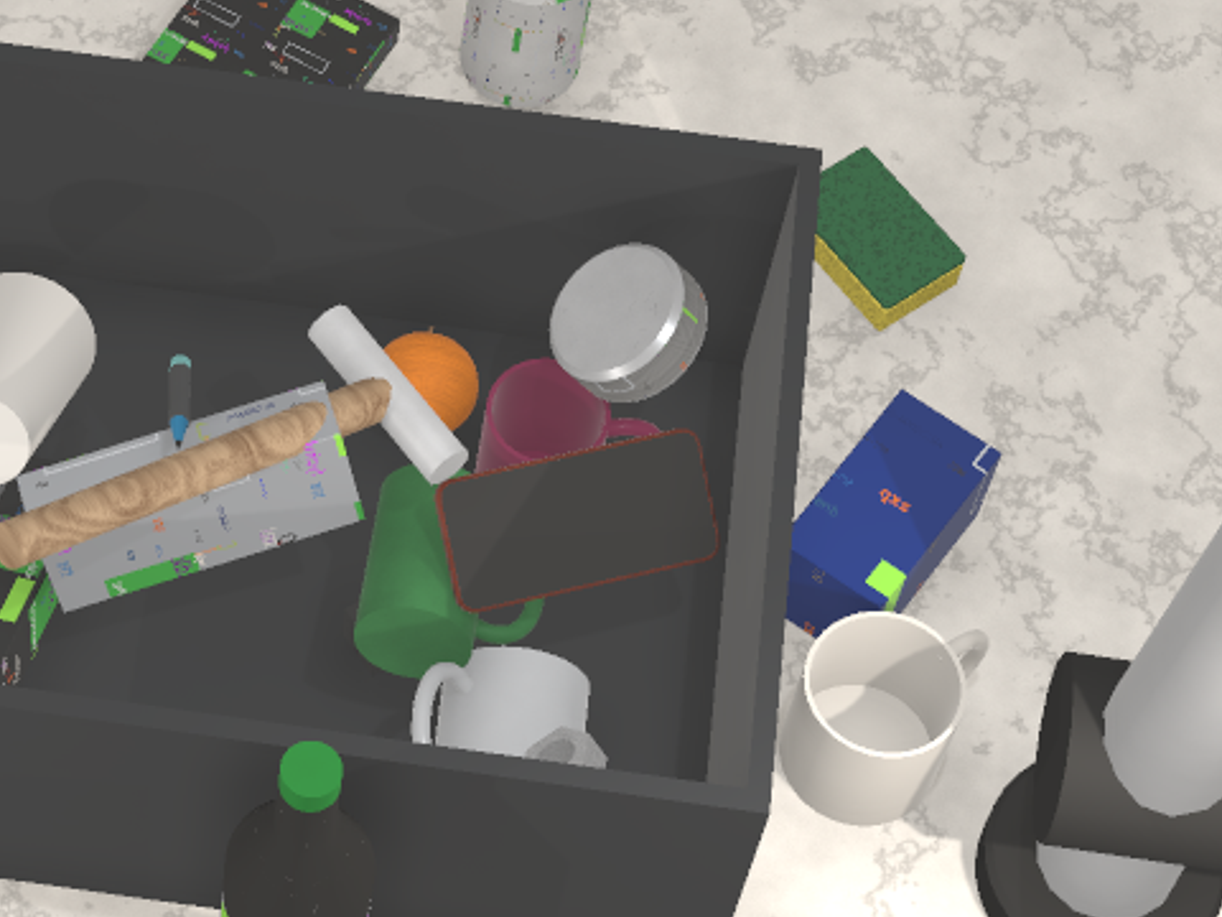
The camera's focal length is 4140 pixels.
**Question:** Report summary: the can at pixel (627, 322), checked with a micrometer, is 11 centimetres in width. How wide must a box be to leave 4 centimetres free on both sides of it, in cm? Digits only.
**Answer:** 19

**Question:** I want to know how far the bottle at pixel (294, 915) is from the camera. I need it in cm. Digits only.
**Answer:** 272

